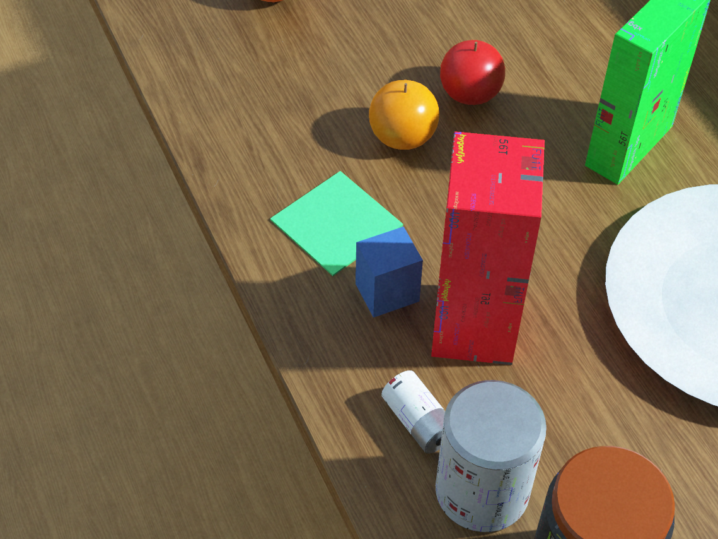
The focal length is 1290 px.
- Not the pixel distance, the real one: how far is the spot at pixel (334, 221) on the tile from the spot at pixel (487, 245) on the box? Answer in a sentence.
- It comes to 24.5 centimetres.
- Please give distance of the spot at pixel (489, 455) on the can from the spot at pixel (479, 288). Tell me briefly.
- Around 14.9 centimetres.
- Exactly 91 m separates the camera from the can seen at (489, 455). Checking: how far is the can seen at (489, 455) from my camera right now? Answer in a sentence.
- It looks closer to 91.2 centimetres, so I'd double-check that 91 m.
